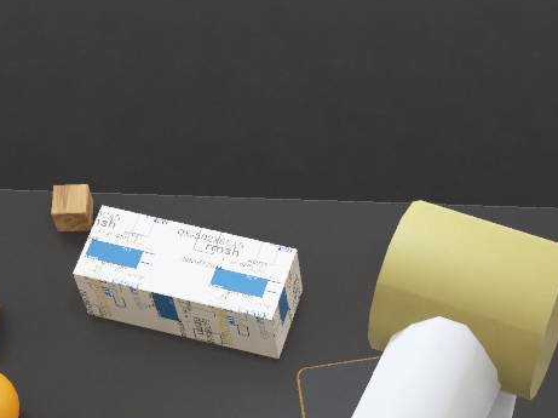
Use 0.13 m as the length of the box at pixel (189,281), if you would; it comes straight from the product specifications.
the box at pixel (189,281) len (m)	0.13
